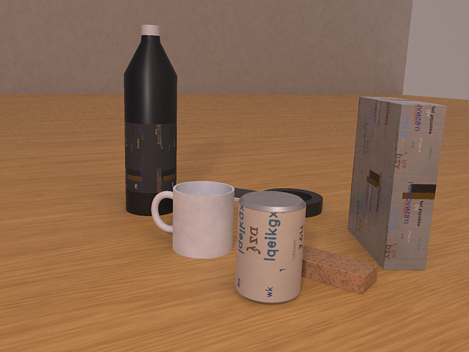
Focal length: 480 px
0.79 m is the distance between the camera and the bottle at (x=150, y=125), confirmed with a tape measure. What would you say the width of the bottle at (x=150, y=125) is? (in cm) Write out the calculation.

Depth = 79.0 cm (as stated)
Opposite edges: (124, 120), (176, 120)
Size in pixels = 176 - 124 = 52 px
True size = depth * size in pixels / focal length = 79.0 * 52 / 480 = 8.6 cm
